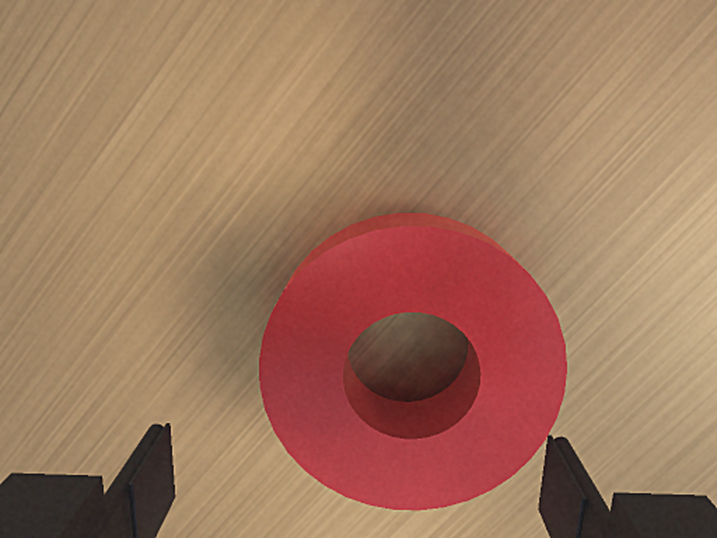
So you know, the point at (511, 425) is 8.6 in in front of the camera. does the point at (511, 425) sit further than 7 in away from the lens Yep
